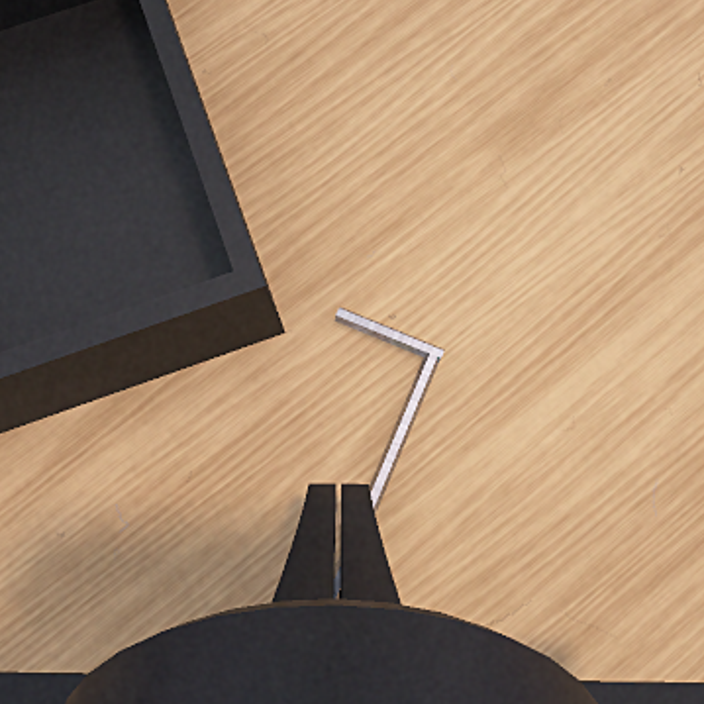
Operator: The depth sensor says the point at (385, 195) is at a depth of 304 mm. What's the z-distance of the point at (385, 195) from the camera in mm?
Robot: 304
